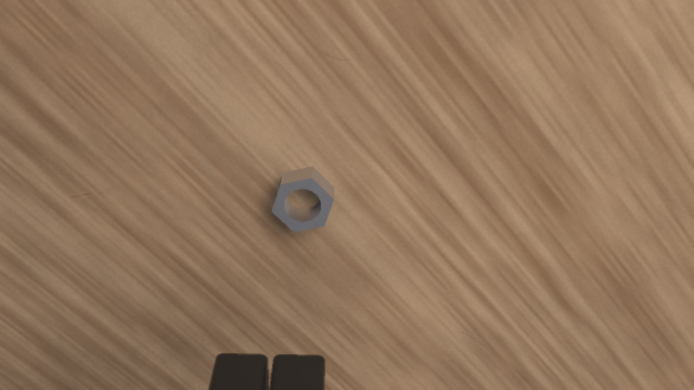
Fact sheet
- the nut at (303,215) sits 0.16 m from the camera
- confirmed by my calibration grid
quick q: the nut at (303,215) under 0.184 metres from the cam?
Yep.
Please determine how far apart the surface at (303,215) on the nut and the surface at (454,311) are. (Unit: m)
Around 0.051 metres.
